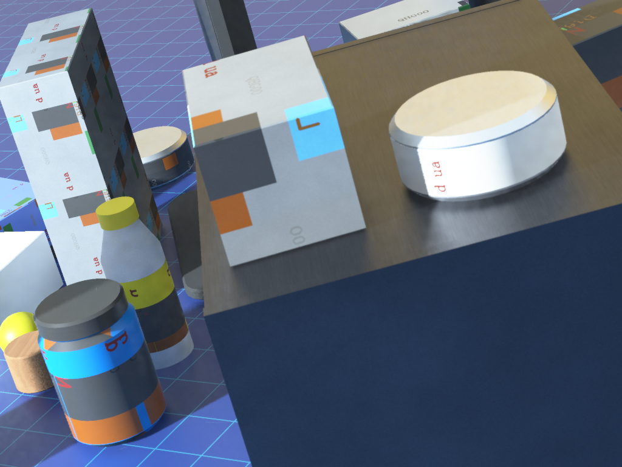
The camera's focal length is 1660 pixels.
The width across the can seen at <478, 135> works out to 8.3cm.
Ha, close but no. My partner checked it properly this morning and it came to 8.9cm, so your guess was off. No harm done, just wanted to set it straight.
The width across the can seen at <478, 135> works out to 8.9cm.
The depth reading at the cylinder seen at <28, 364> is 137.8cm.
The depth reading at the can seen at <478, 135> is 84.7cm.
